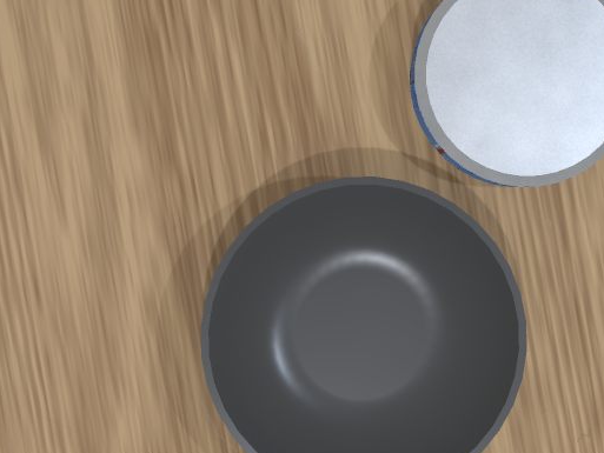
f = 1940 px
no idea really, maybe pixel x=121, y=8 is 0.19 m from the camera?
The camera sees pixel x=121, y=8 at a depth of 0.77 m.
